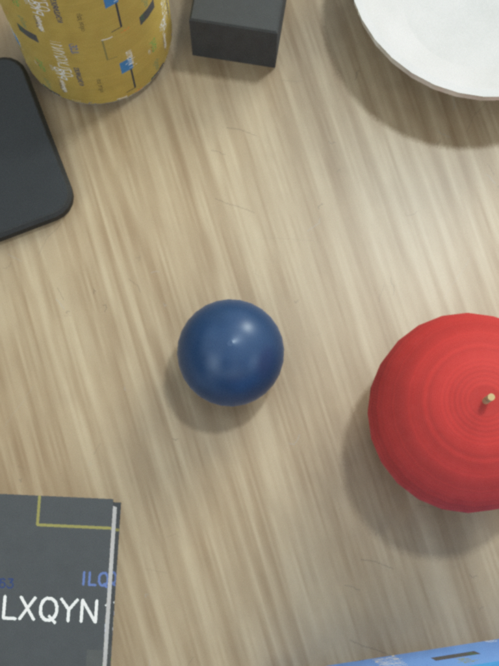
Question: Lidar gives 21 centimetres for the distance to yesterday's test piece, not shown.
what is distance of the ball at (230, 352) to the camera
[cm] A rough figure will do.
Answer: approximately 47 centimetres

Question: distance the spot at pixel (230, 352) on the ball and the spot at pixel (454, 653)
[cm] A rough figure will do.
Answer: approximately 14 centimetres

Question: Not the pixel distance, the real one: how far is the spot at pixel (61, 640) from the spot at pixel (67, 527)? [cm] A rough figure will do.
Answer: approximately 4 centimetres

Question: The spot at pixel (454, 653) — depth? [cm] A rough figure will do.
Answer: approximately 46 centimetres

